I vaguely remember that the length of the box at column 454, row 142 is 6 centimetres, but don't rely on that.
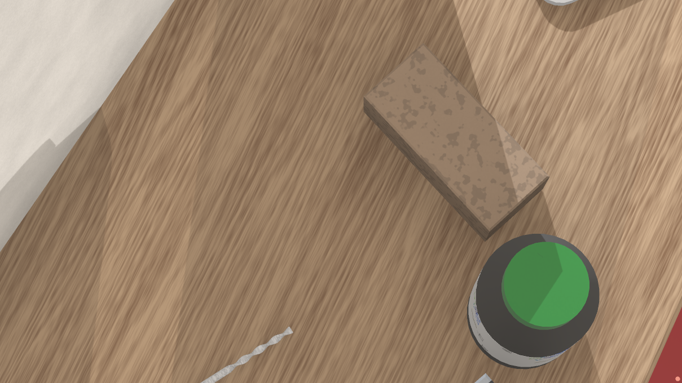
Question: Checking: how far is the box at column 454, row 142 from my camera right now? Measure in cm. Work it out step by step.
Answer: Real size: about 7.5 cm
Endpoints: (389, 72), (518, 210)
Size in the image = sqrt((518 - 389)^2 + (210 - 72)^2) = 189 px
Focal length: about 2100 px
Depth = focal length * real size / size in the image = 2100 * 7.5 / 189 = 83.3 cm
